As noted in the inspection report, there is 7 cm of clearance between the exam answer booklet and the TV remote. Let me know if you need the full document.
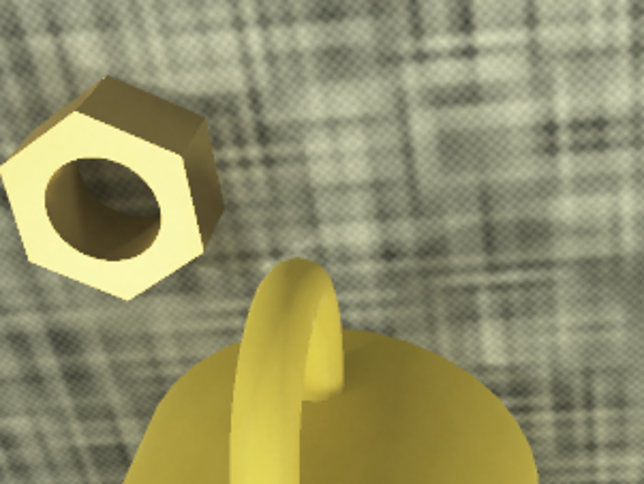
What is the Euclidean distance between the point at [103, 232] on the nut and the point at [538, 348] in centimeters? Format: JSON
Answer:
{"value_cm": 9}
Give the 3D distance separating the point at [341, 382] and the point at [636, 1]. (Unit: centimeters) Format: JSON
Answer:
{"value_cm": 9}
